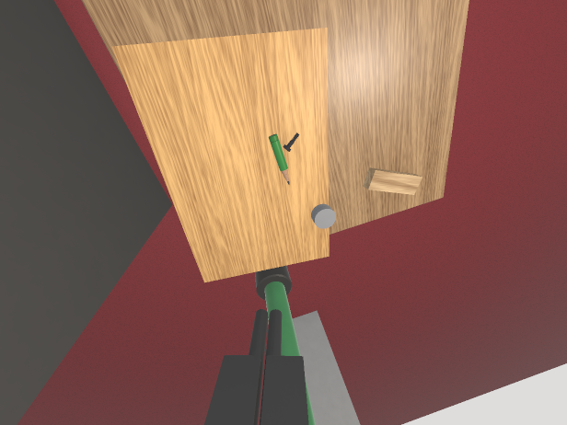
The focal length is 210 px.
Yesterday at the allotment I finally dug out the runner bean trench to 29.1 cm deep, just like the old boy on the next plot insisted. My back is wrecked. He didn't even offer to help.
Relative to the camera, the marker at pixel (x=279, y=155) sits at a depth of 37.8 cm.
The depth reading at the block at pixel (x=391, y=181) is 43.9 cm.
